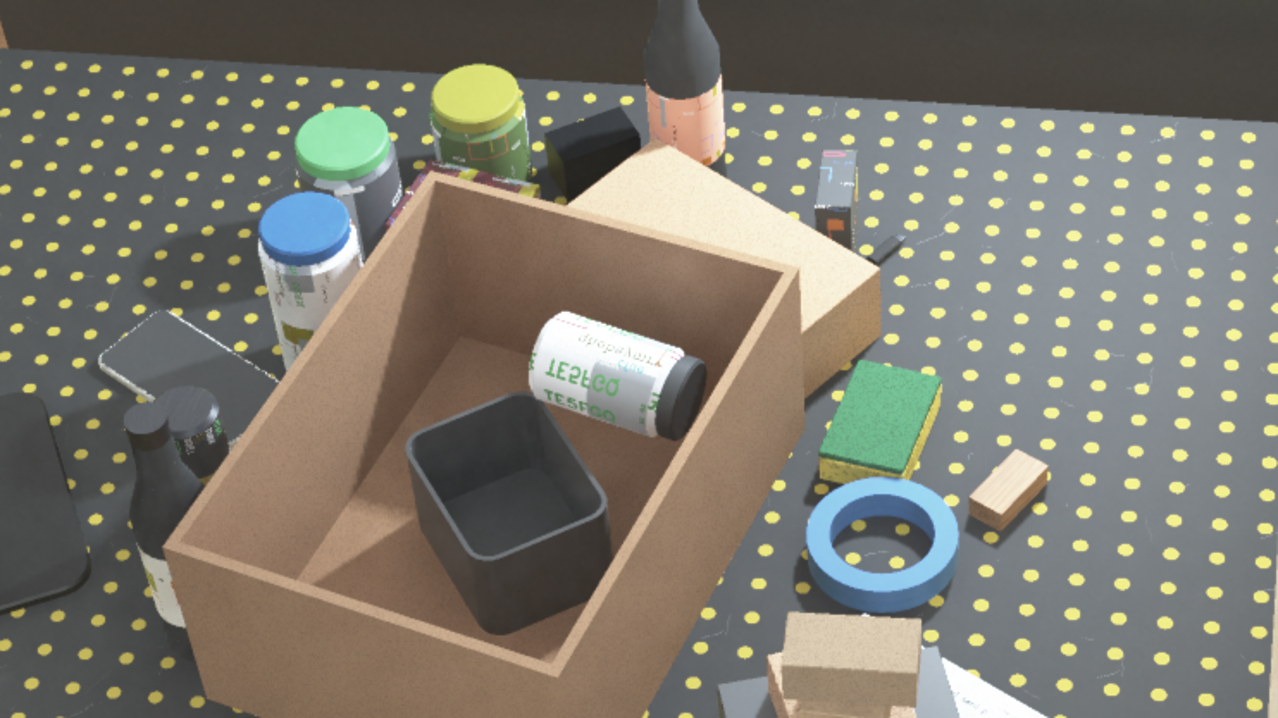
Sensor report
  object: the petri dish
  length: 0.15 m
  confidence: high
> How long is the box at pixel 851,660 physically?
0.09 m.
